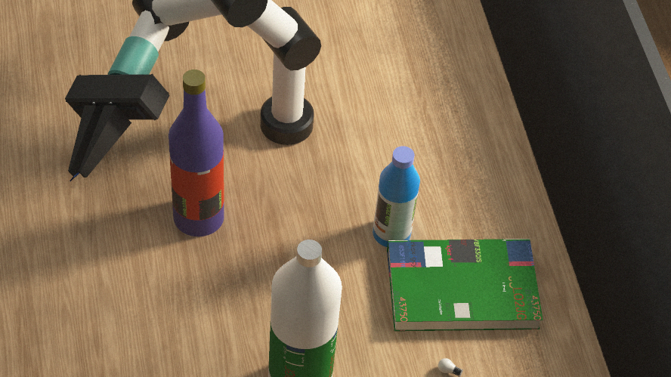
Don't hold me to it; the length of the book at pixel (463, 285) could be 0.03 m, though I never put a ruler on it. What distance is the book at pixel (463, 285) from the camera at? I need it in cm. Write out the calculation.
Real size ≈ 21.1 cm
Endpoints: (389, 285), (536, 283)
Apparent size = √((536 - 389)² + (285 - 283)²) = 147 px
Focal length ≈ 1430 px
Distance from the camera = focal length × real size / apparent size = 1430 × 21.1 / 147 = 205.3 cm
